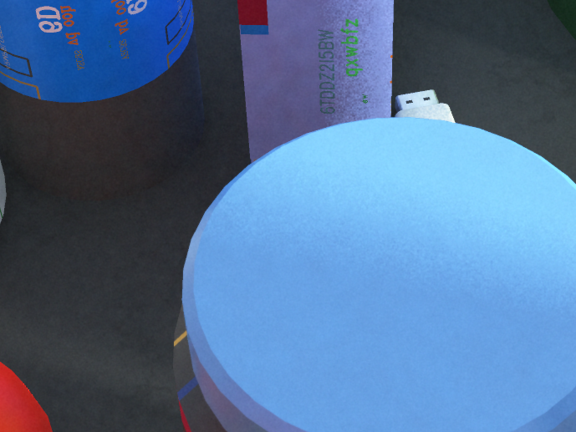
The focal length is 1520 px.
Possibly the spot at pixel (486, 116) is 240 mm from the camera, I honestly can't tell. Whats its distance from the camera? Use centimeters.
Roughly 44.8 cm.

